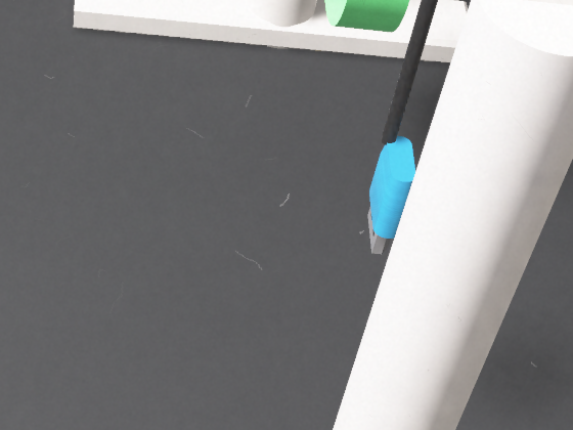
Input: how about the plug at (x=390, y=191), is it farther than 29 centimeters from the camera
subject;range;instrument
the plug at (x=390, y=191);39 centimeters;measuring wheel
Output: Yes.
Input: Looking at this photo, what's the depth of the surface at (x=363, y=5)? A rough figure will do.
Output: 47 centimeters.
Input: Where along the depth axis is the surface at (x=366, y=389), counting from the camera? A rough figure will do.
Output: 35 centimeters.
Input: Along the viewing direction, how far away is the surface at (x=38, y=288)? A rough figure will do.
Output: 51 centimeters.
